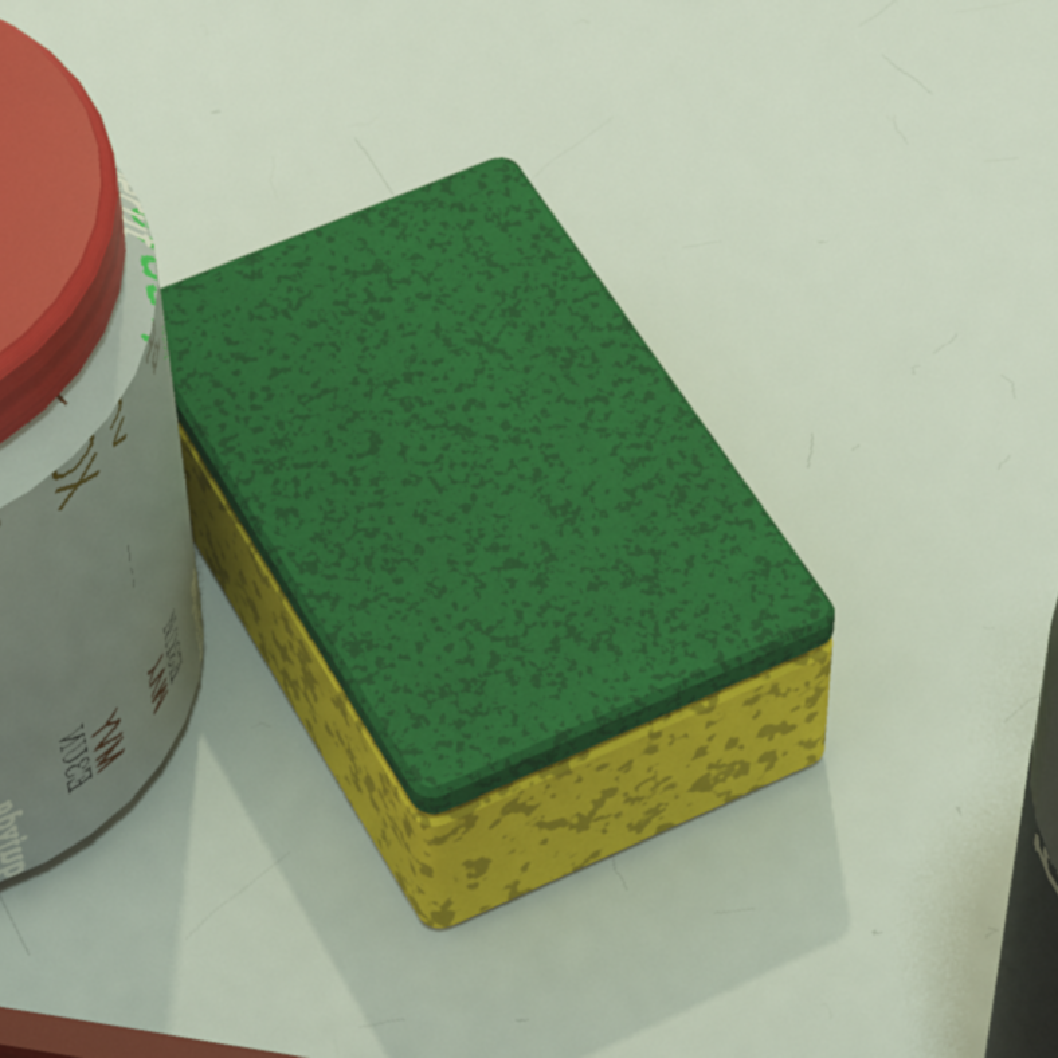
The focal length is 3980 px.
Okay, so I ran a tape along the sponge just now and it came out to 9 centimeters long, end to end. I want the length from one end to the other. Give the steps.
Actual span = 9.0 cm (from the question)
No estimate is needed, so the answer is 9.0 cm.
